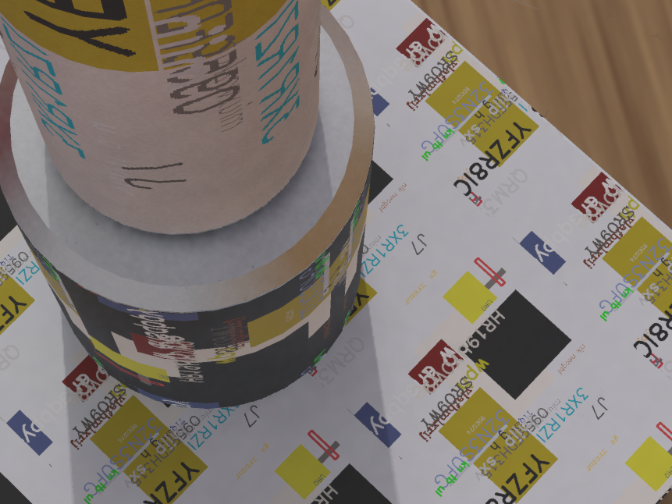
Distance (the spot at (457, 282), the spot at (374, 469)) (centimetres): 5
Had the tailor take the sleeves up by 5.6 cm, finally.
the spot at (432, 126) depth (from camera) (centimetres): 50
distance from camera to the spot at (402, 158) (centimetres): 50
